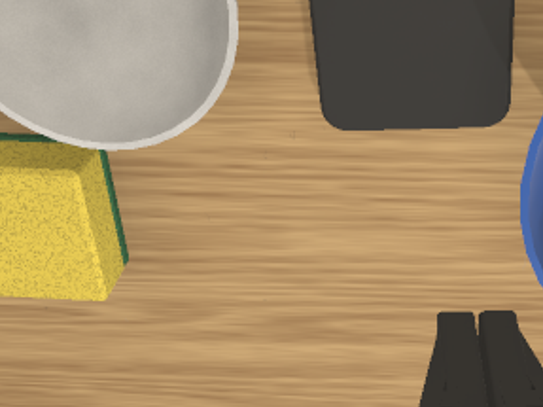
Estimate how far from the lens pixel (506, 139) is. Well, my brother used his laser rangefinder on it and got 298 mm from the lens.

298 mm

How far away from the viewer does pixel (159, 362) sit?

401 mm

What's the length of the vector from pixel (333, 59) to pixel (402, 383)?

181 mm

